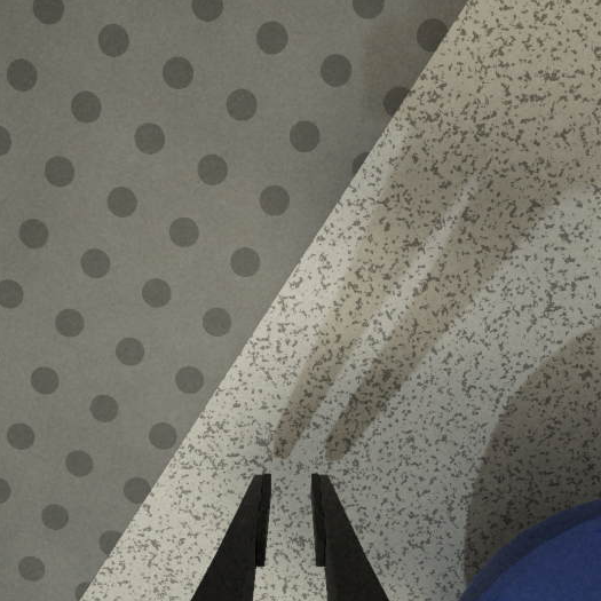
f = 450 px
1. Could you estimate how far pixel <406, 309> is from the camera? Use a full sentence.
The z-distance from the camera to pixel <406, 309> is 13.1cm.
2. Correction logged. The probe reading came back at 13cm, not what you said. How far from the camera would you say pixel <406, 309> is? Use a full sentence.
The range from the camera to pixel <406, 309> is 13cm.
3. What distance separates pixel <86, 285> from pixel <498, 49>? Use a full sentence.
A string stretched from pixel <86, 285> to pixel <498, 49> would measure 13.4cm.
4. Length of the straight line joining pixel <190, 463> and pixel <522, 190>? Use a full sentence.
From pixel <190, 463> to pixel <522, 190> it is 12.6cm.
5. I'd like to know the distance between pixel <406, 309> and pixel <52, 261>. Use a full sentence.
As the crow flies, pixel <406, 309> to pixel <52, 261> is 10.5cm.
